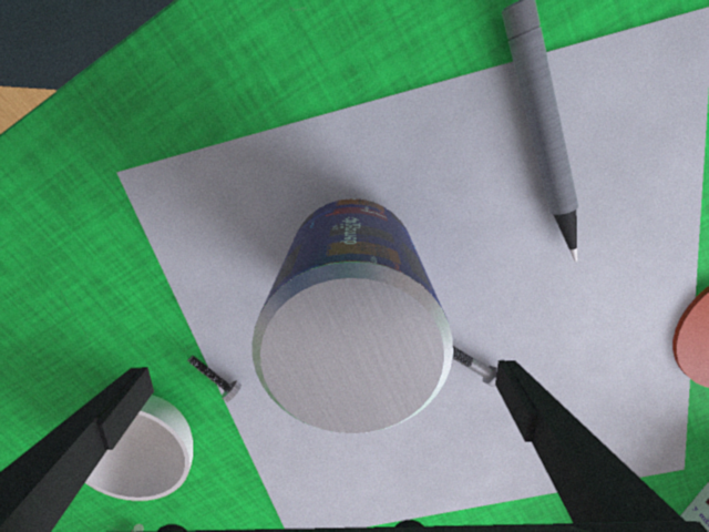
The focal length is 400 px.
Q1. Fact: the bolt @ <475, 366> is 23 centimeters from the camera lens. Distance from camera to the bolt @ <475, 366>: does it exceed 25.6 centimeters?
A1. No.

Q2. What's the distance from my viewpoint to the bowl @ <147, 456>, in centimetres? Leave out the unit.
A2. 25.6

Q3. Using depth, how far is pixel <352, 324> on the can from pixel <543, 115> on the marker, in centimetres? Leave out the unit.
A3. 13.2

